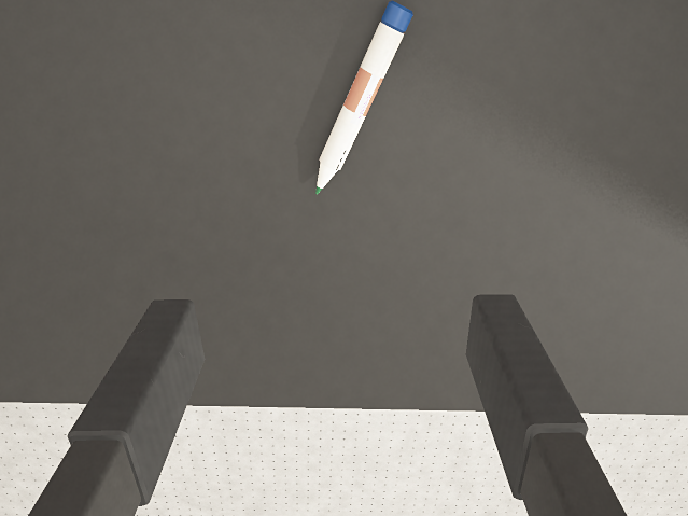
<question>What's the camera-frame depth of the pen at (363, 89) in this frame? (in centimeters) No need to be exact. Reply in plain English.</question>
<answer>Its depth is about 20 centimeters.</answer>
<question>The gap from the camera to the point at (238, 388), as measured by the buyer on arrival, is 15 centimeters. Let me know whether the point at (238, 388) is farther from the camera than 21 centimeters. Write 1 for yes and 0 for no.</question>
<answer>0</answer>
